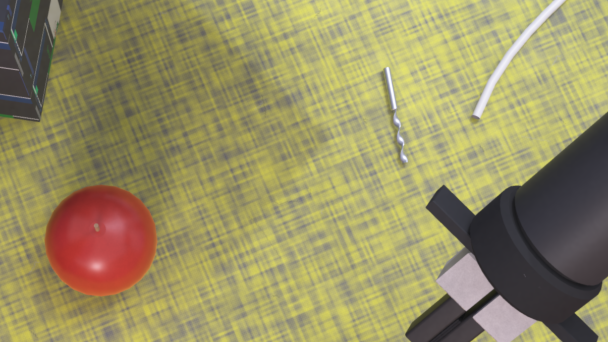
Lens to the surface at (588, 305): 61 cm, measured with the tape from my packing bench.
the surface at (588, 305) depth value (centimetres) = 61
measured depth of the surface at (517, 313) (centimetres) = 46
